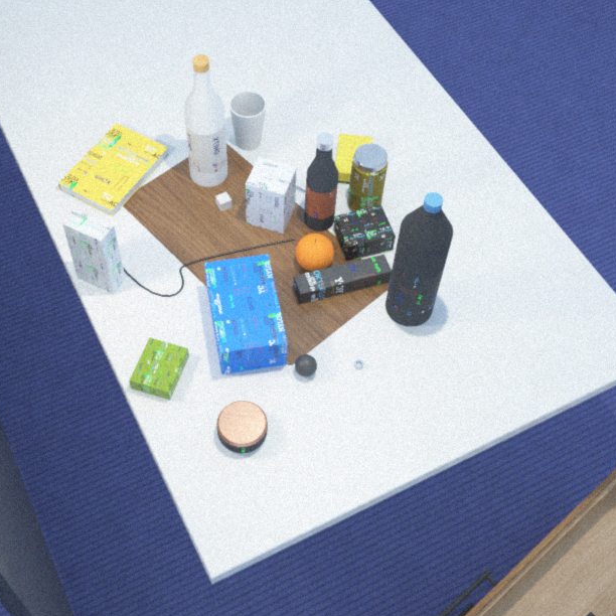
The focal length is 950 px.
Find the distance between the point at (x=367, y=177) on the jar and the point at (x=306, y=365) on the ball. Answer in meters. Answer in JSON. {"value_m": 0.38}
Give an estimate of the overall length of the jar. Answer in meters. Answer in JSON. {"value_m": 0.13}
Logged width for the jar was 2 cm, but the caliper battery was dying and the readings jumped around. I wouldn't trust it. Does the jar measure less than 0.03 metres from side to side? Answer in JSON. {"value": false}
